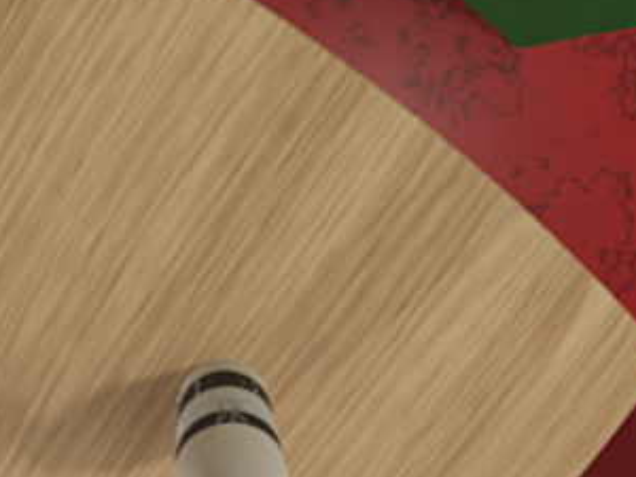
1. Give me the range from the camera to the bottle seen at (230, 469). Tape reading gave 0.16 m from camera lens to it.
It's 0.16 m, as stated.
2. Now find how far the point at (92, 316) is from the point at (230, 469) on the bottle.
Straight line: 0.09 m.
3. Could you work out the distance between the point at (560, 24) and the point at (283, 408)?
I get 0.53 m.
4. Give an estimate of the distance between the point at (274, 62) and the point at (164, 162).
0.05 m
